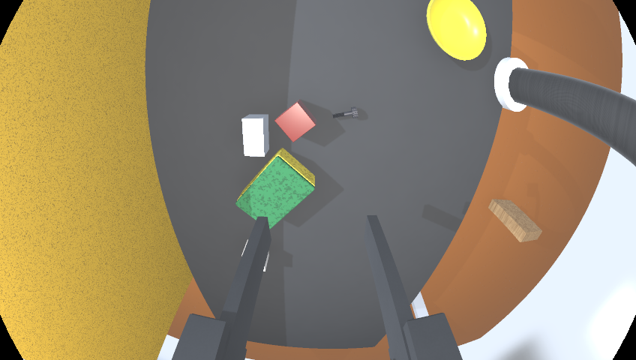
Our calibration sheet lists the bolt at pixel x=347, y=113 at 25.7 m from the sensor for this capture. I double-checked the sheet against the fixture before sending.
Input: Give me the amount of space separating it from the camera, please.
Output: I think there's been a mix-up: it looks like 25.7 cm, not 25.7 m.
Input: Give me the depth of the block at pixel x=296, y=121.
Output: approximately 23.8 cm
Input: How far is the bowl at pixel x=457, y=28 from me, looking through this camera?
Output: approximately 19.8 cm
